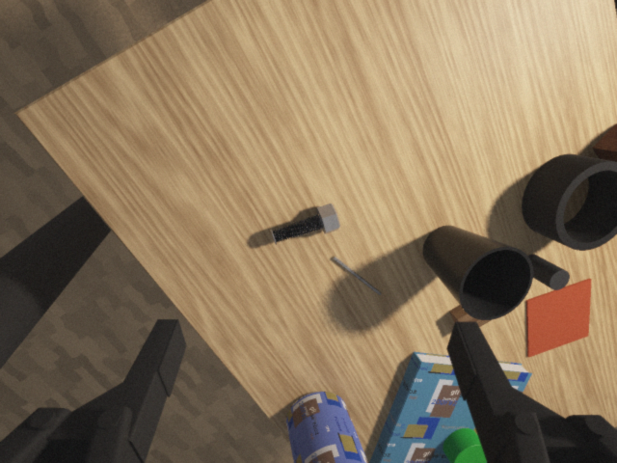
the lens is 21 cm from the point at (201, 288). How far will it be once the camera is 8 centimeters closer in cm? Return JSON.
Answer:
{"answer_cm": 13}
